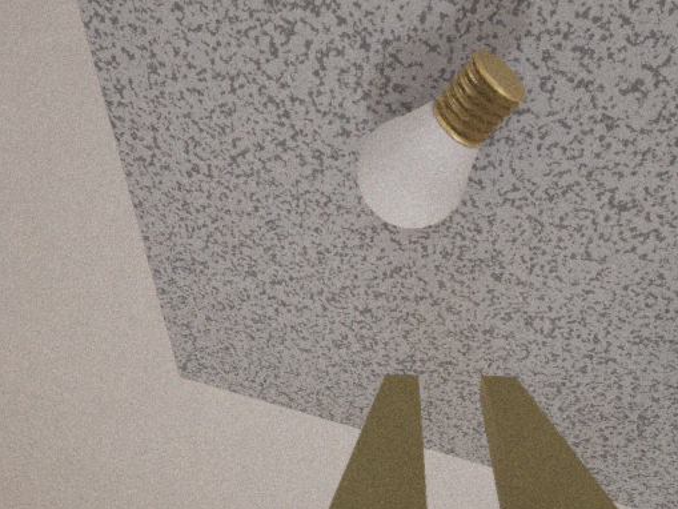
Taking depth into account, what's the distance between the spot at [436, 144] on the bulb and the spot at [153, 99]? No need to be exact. 10 centimetres
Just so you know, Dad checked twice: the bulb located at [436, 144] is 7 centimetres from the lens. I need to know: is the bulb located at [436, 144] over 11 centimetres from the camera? no
